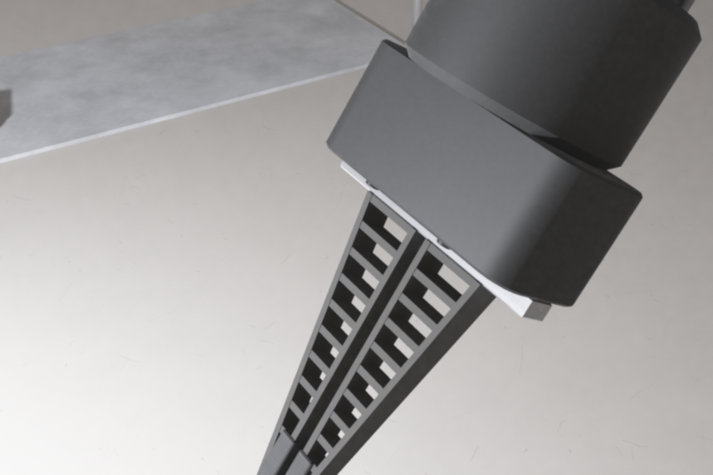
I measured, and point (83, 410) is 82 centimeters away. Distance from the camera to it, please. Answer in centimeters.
The camera is 82 centimeters from point (83, 410).
